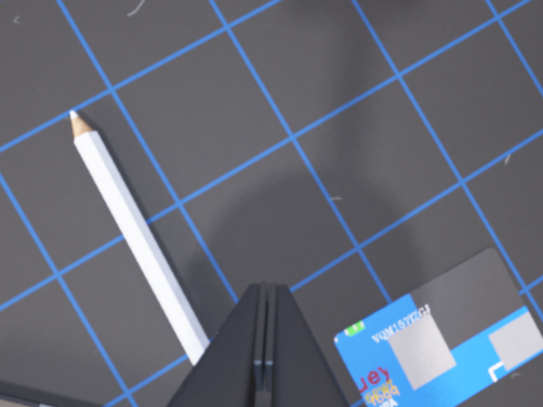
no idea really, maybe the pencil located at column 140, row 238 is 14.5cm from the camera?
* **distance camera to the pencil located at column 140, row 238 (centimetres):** 17.3
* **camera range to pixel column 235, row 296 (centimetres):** 18.5
